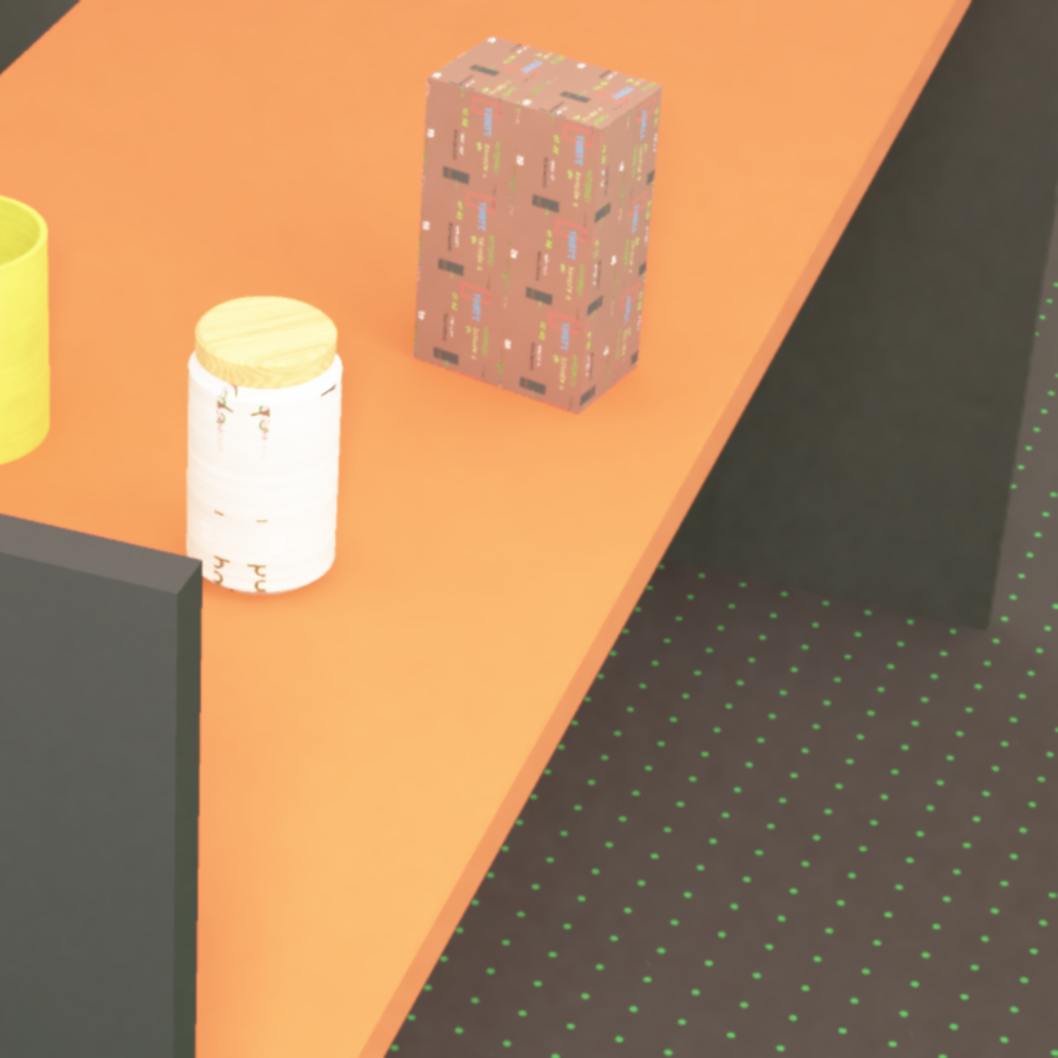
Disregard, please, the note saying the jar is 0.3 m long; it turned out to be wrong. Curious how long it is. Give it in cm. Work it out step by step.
Distance from the camera ≈ 164.9 cm
Edges: (262, 594), (265, 297)
Size in pixels = √((265 - 262)² + (594 - 297)²) = 297 px
Focal length ≈ 3510 px
Actual size = distance from the camera · size in pixels / focal length = 164.9 · 297 / 3510 = 14.0 cm
